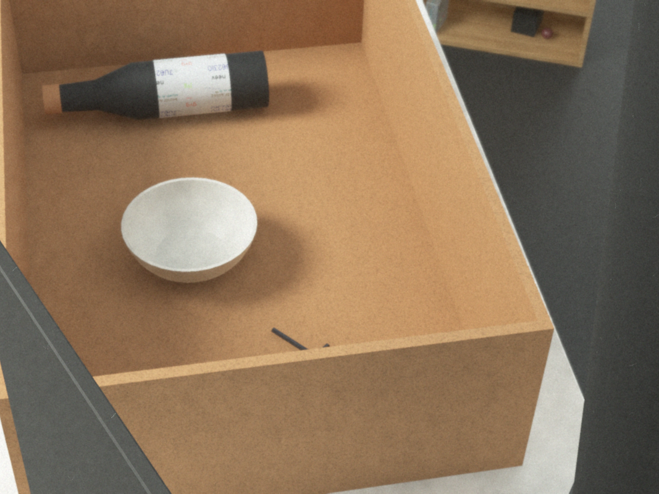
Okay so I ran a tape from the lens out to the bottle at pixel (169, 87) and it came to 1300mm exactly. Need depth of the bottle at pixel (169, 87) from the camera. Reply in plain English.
That's 1300mm.

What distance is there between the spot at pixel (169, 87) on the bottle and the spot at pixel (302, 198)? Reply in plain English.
Straight line: 182mm.

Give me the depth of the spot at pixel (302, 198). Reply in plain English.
That's 1260mm.

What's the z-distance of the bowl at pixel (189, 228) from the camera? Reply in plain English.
It's 1218mm away.

